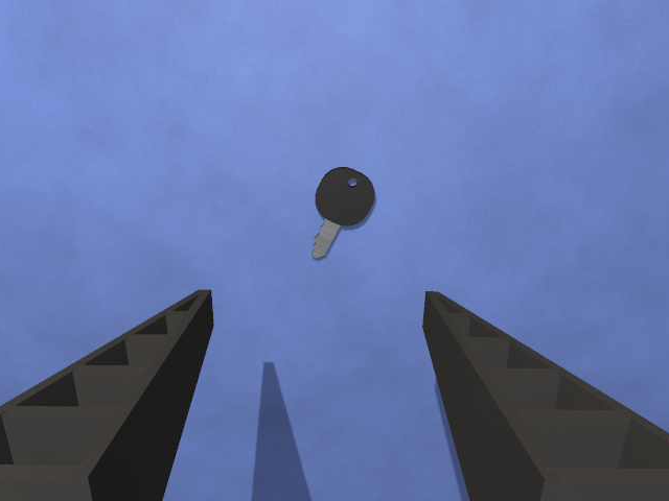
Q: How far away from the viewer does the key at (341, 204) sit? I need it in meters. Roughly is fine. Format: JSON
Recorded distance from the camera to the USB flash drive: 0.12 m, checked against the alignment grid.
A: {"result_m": 0.22}
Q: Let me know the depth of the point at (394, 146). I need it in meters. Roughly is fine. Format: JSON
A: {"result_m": 0.21}
